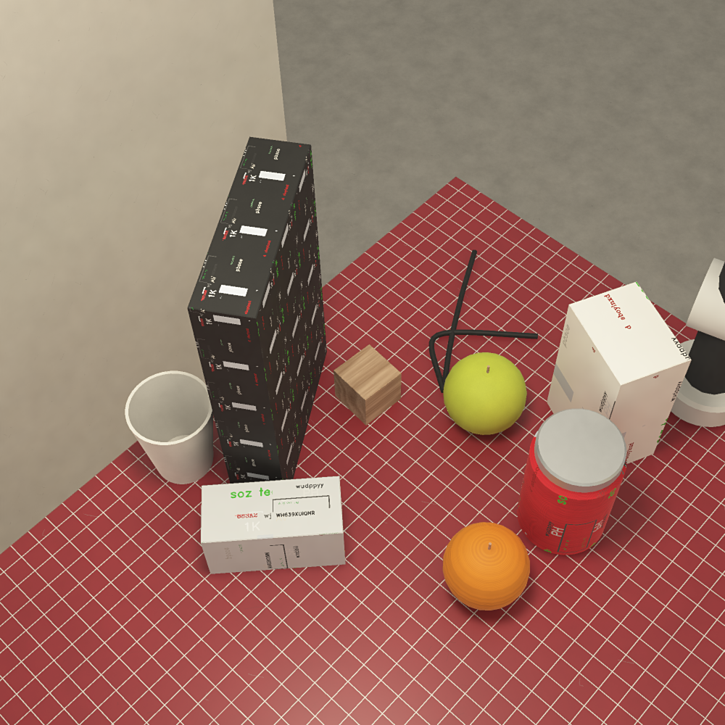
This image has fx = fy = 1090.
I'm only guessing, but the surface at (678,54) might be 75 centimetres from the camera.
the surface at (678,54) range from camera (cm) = 284
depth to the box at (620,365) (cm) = 95
